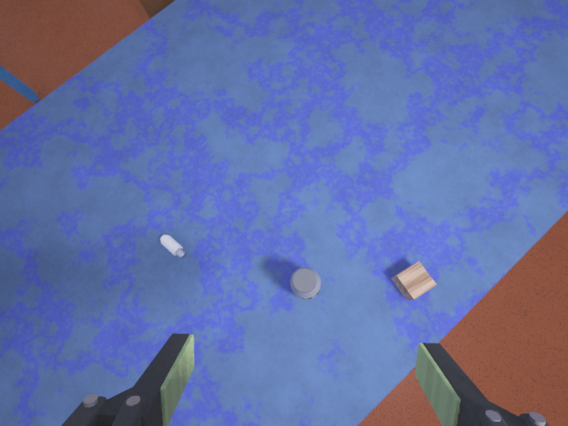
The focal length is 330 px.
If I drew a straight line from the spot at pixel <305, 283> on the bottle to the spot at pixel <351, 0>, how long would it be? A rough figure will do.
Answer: around 61 centimetres
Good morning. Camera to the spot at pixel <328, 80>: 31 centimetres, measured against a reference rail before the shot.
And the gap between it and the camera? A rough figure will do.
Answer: 31 centimetres
